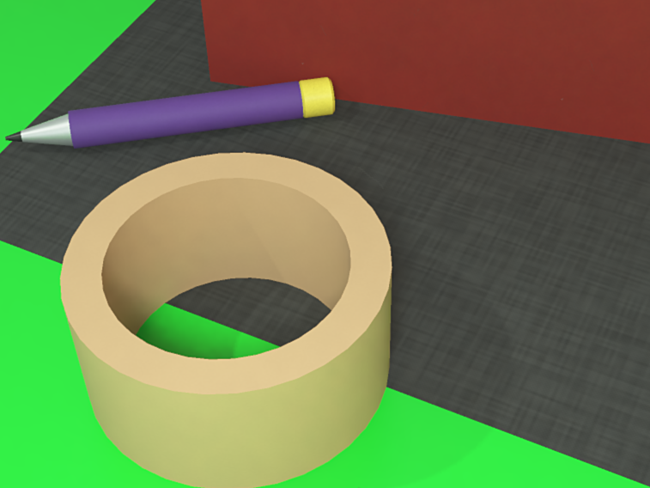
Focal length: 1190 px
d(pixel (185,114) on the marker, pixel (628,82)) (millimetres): 171
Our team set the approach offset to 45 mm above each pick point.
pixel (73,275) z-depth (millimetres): 362
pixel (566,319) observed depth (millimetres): 408
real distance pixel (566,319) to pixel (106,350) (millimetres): 160
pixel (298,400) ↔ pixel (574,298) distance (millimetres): 123
